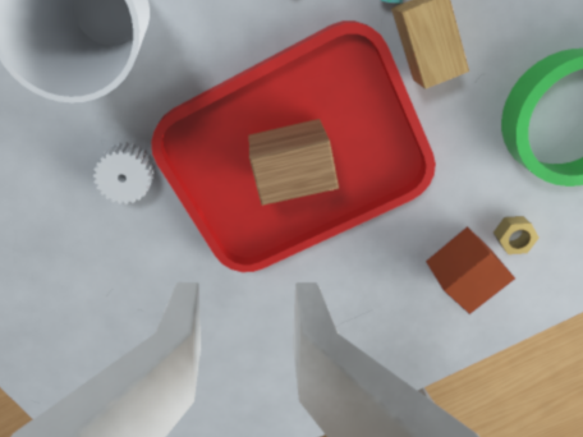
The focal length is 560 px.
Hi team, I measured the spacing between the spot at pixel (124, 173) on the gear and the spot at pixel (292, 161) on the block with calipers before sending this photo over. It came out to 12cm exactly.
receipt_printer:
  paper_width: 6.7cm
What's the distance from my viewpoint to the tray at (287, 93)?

38.6cm

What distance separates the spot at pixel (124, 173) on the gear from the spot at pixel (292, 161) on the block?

12cm

